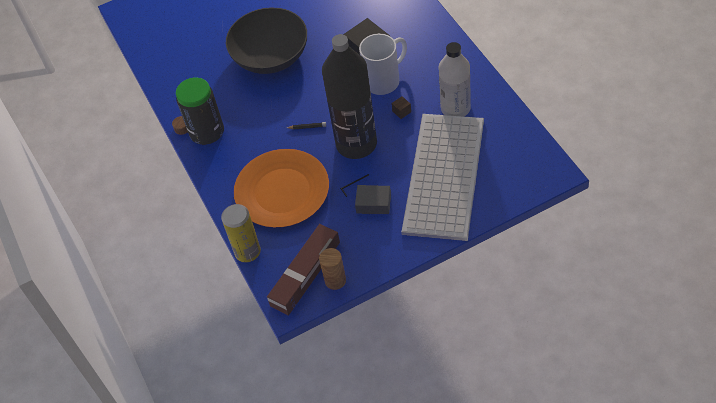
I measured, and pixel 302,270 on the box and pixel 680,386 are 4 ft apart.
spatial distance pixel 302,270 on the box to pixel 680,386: 4 ft
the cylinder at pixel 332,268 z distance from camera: 6.4 ft
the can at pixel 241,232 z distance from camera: 6.5 ft
